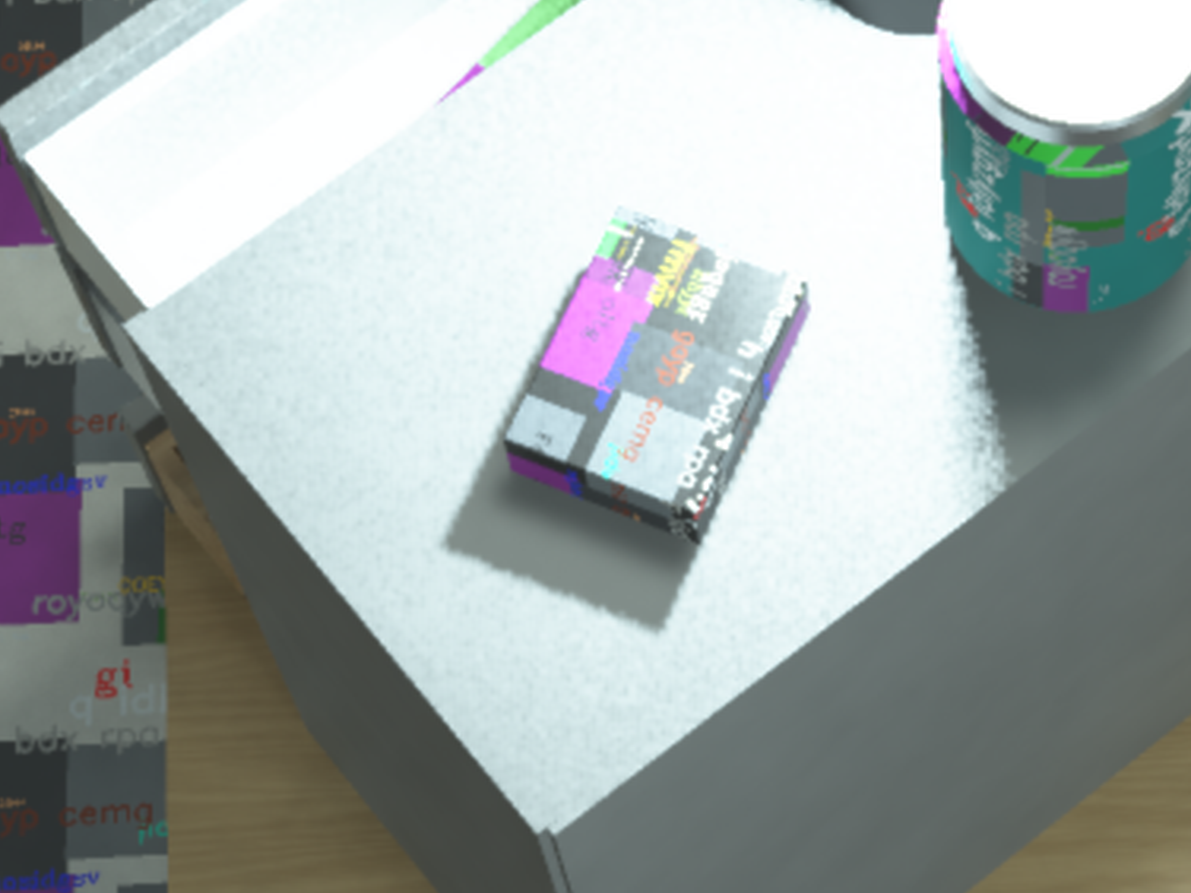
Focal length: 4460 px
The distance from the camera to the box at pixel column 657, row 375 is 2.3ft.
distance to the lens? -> 2.3ft
